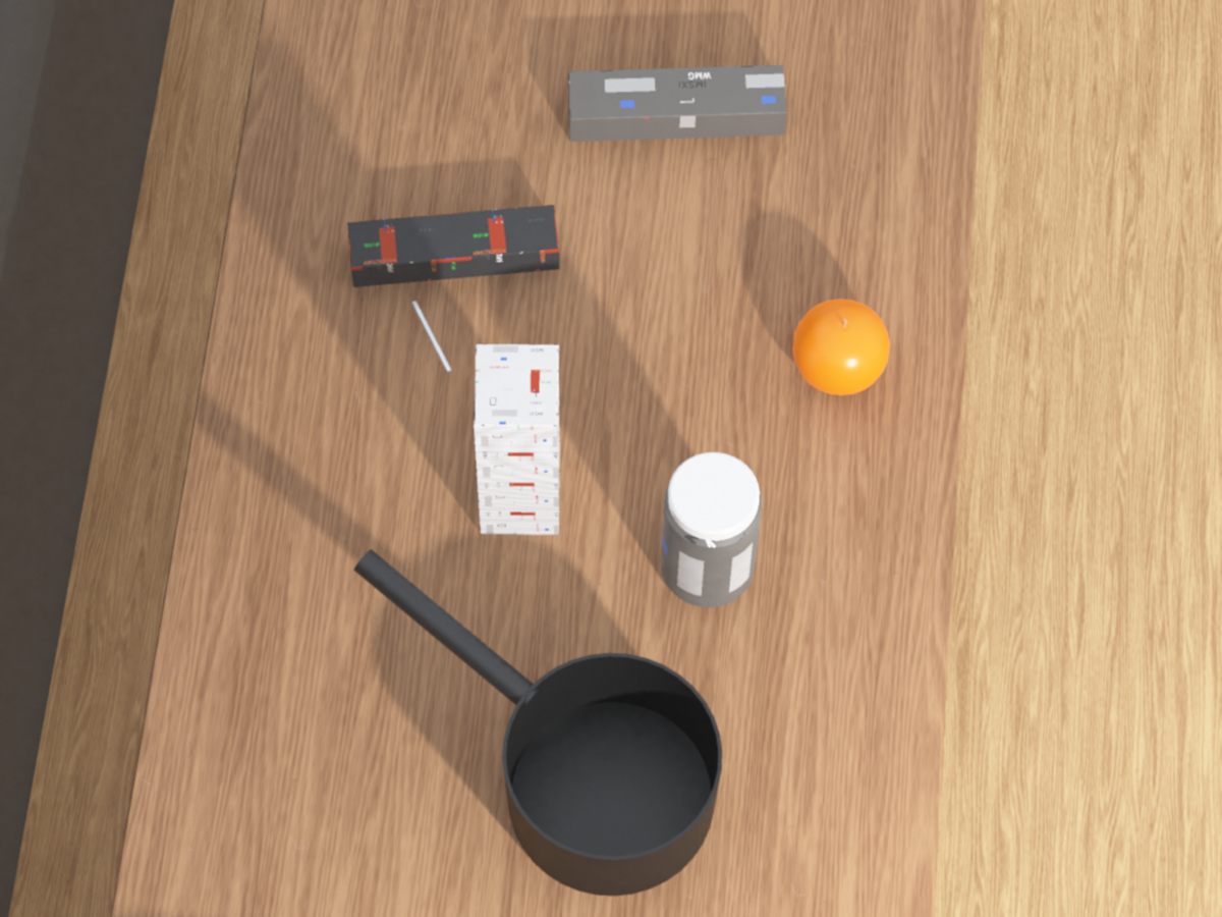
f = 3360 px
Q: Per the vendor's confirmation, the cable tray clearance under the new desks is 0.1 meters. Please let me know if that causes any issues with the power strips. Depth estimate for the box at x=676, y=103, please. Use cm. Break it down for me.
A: Actual size ≈ 6.0 cm
Edges: (676, 69), (678, 138)
Size in pixels = √((678 − 676)² + (138 − 69)²) = 69 px
Distance = focal length × actual size / size in pixels = 3360 × 6.0 / 69 = 292.2 cm
